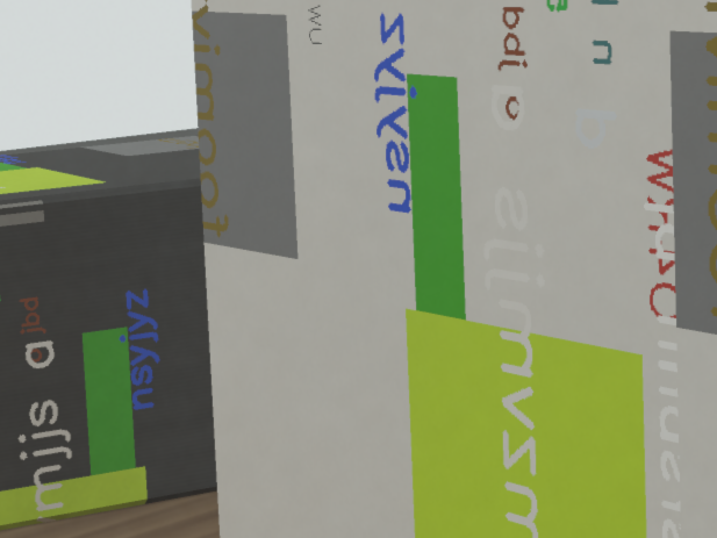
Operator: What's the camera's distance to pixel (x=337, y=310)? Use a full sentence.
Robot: The z-distance from the camera to pixel (x=337, y=310) is 8.7 inches.
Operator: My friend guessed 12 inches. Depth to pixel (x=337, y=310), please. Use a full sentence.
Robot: Seen from the camera, pixel (x=337, y=310) lies at a depth of 8.7 inches.
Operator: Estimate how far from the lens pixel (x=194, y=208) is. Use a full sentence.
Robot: The distance between the lens and pixel (x=194, y=208) is 11.3 inches.
